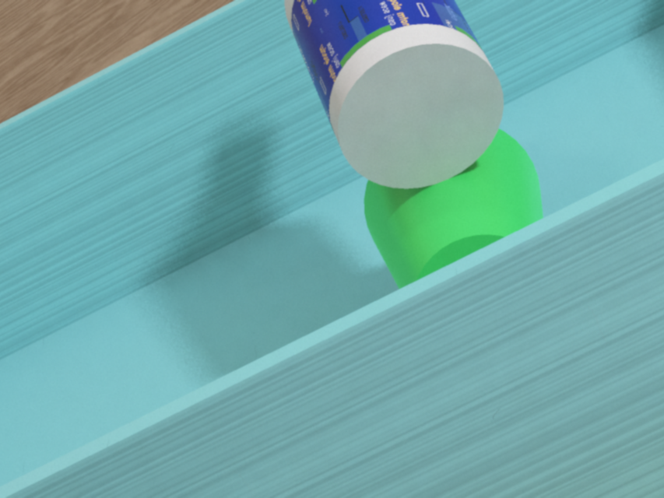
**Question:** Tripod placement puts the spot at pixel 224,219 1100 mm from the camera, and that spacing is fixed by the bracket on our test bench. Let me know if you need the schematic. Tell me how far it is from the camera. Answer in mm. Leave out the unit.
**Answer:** 1100

